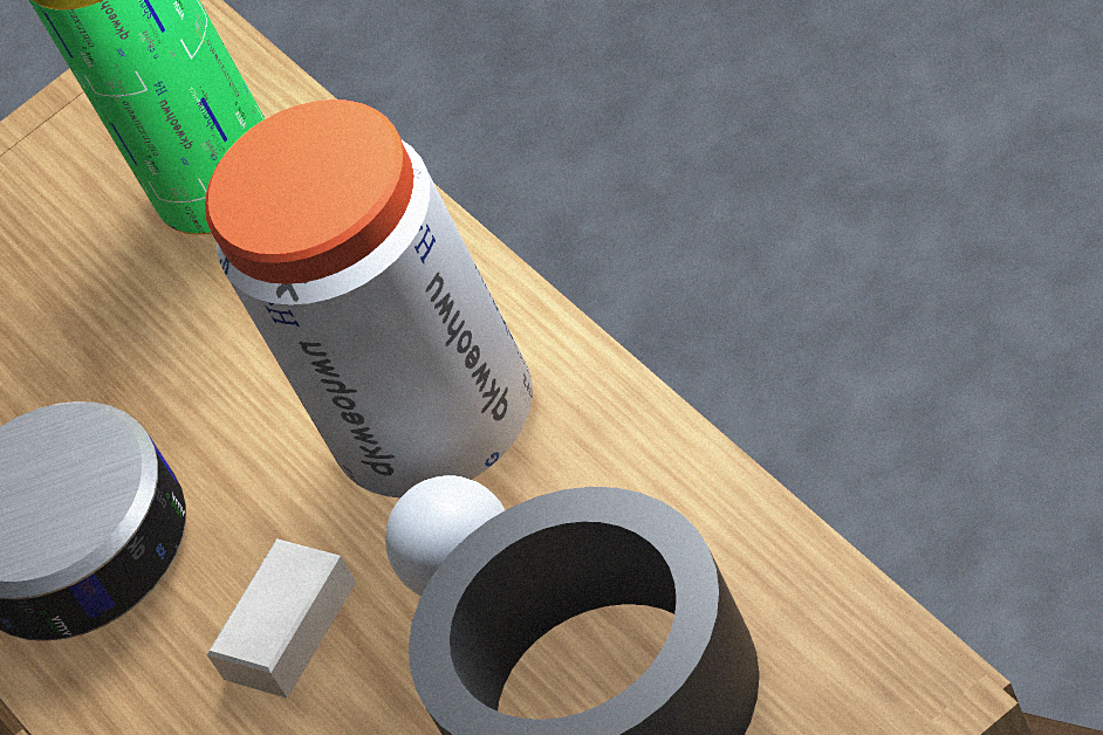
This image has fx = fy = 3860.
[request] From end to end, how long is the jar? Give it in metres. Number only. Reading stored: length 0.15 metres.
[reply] 0.15
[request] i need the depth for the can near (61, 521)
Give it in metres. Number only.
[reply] 1.42
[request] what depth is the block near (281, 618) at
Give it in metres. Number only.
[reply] 1.39
